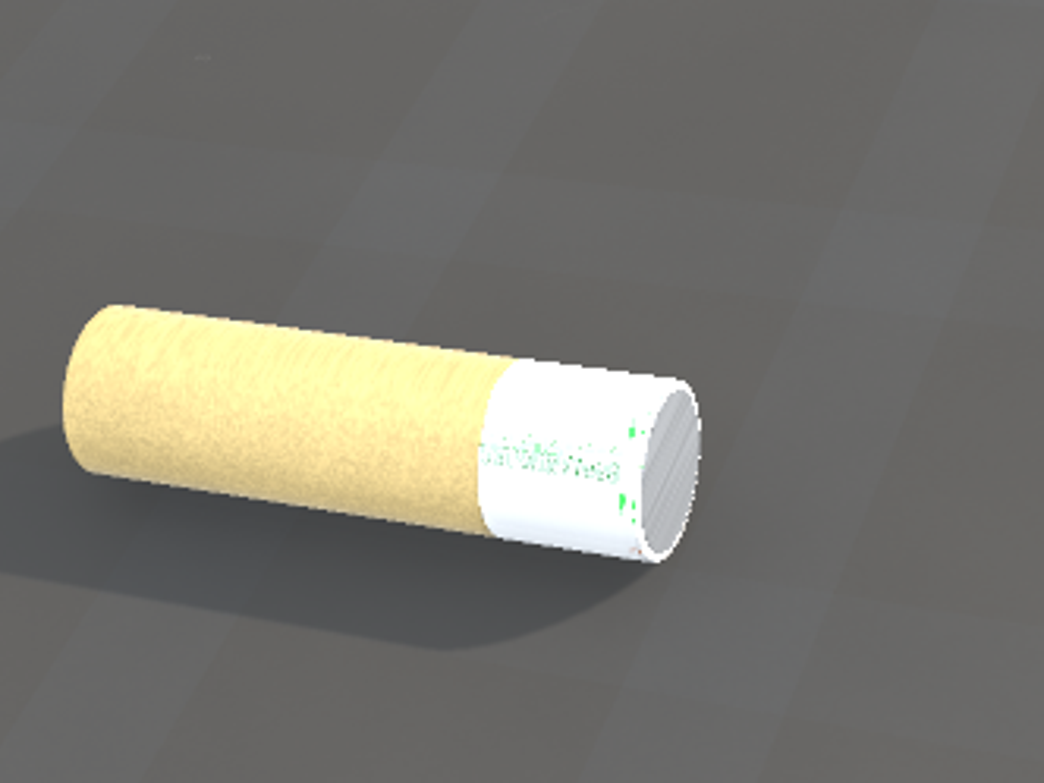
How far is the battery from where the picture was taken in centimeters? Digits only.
29.3

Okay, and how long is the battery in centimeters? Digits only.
6.7

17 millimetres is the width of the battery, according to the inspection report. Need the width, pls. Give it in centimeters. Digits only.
1.7

